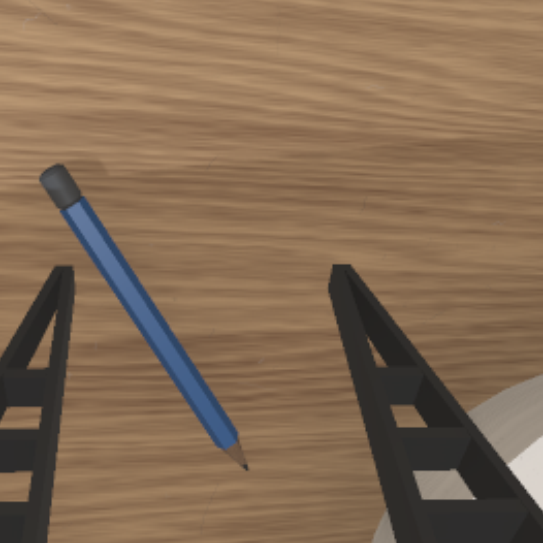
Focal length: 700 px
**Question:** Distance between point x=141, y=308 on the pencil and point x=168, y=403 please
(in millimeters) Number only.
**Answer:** 33

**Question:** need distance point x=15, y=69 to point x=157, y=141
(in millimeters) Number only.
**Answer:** 40

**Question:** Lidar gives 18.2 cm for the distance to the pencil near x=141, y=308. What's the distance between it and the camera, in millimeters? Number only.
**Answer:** 182

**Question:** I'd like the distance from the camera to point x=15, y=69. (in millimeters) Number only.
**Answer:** 160

